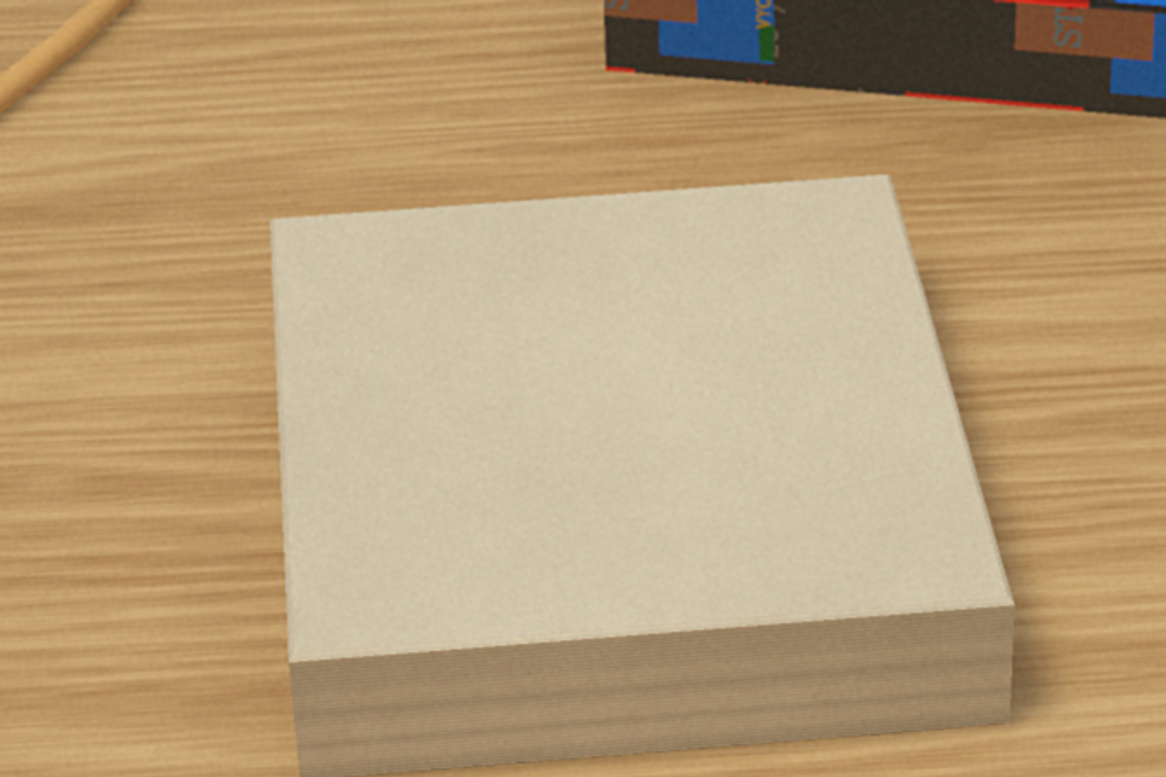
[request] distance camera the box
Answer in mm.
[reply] 549 millimeters
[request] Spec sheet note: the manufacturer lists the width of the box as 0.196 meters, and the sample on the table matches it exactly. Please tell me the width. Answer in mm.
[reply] 196 millimeters
